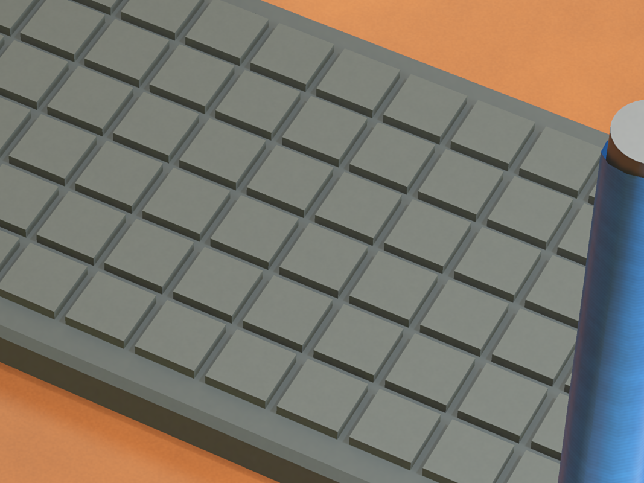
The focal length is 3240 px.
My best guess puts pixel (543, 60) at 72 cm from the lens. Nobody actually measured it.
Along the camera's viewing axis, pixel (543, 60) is 86 cm out.
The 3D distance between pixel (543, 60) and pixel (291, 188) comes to 9 cm.
